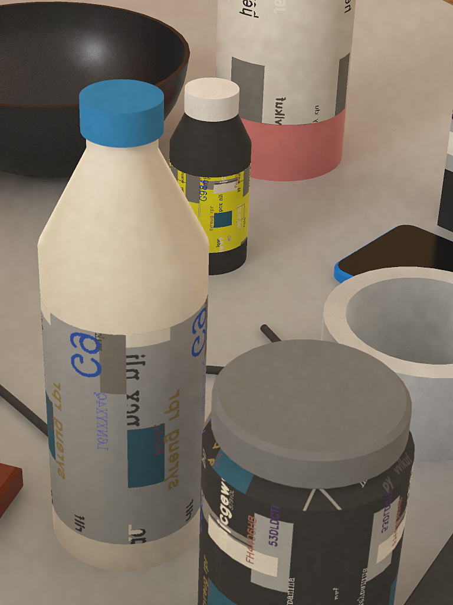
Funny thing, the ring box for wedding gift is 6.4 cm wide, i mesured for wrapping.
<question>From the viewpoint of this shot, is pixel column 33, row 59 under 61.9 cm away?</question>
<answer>no</answer>
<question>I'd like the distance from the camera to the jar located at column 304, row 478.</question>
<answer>roughly 39.9 cm</answer>
